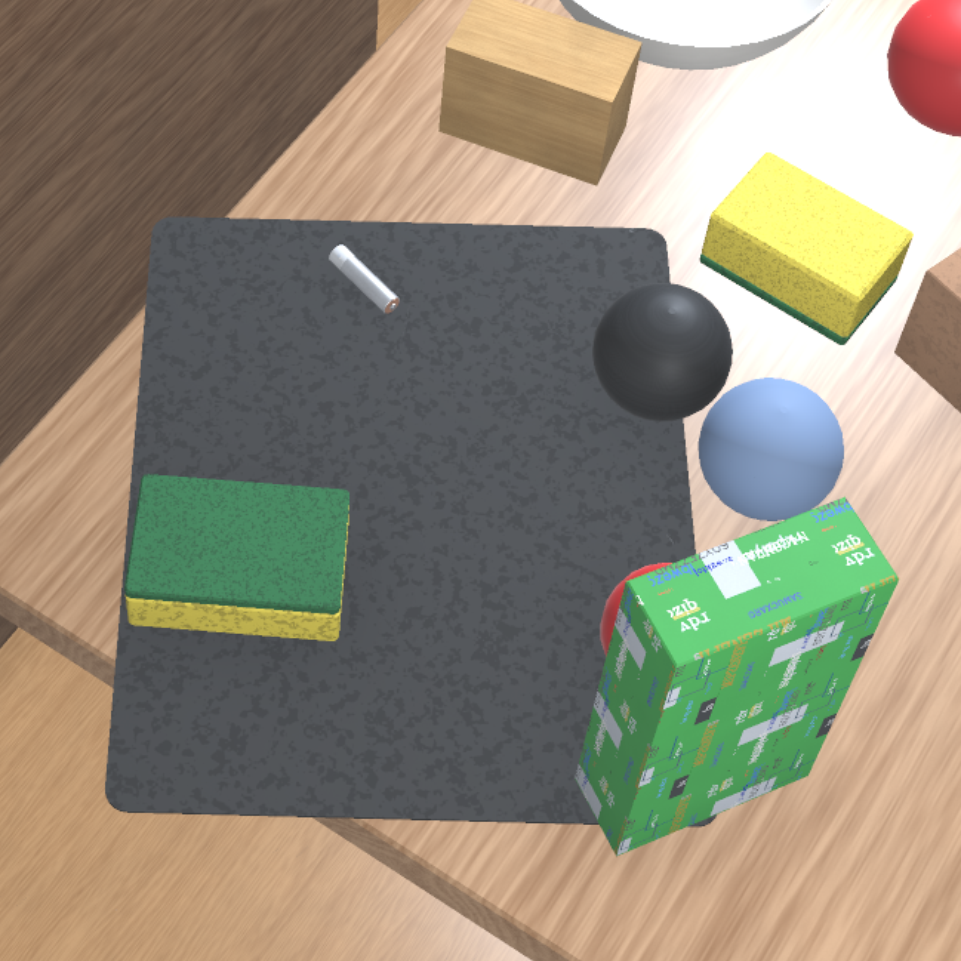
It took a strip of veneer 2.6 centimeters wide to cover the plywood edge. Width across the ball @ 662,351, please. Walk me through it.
Distance from the camera ≈ 103.1 cm
Opposite edges: (593, 352), (732, 352)
Apparent size = 732 - 593 = 139 px
Focal length ≈ 2180 px
Actual size = distance from the camera · apparent size / focal length = 103.1 · 139 / 2180 = 6.6 cm
